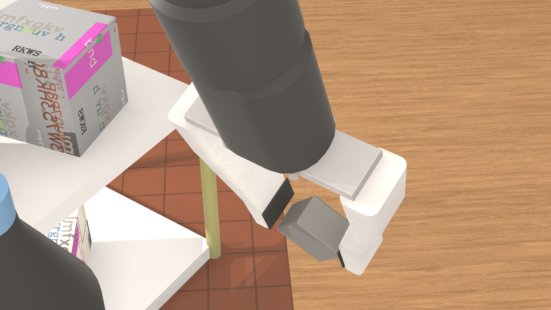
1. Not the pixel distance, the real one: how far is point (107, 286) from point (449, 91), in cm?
188.6 cm.
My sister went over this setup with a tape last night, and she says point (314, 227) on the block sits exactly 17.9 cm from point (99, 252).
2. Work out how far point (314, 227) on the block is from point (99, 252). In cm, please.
17.9 cm.
